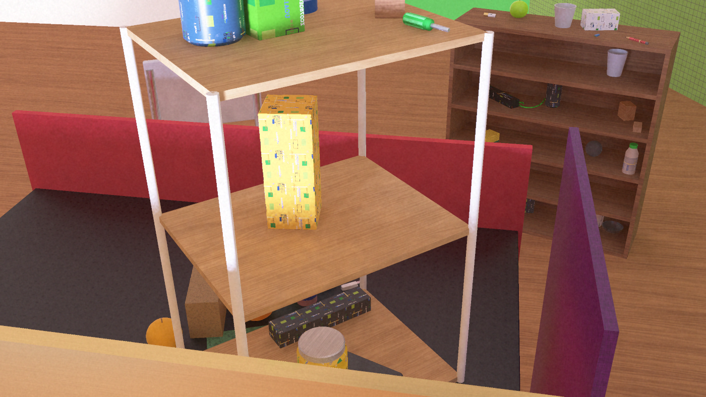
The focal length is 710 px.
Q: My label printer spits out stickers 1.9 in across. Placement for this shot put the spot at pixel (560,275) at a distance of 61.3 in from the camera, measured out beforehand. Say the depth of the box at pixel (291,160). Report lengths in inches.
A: 42.9 in.
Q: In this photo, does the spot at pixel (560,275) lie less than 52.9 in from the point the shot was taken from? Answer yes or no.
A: No.
